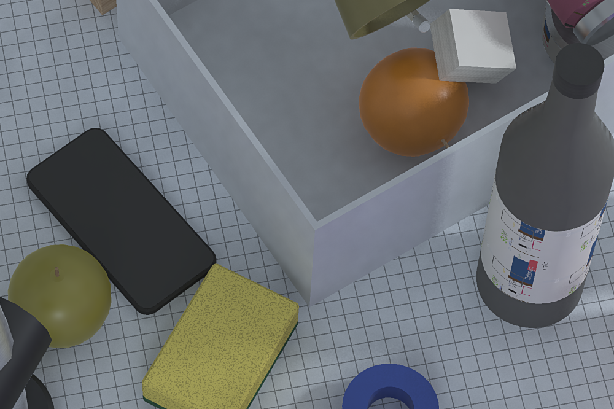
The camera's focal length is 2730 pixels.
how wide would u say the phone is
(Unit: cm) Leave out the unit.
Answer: 7
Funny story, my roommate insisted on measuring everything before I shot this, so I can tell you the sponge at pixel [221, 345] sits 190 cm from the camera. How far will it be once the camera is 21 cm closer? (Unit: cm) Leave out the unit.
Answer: 169
